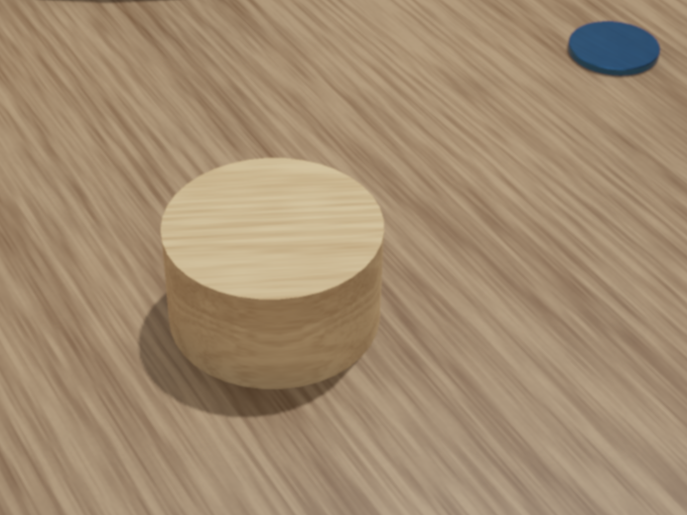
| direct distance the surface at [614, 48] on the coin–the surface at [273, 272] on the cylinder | 5 inches |
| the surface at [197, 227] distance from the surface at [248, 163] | 0.8 inches |
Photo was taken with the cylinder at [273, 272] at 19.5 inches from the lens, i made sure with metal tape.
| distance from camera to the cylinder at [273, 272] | 19.5 inches |
